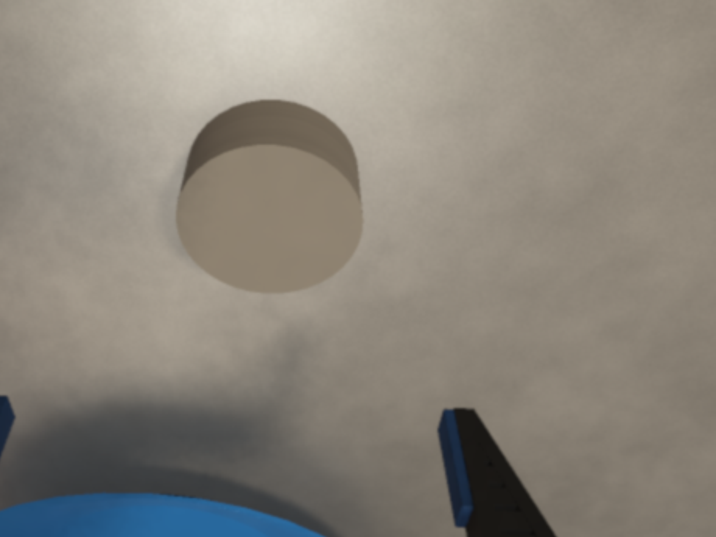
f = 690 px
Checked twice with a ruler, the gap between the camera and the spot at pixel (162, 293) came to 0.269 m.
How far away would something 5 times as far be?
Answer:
1.345 m
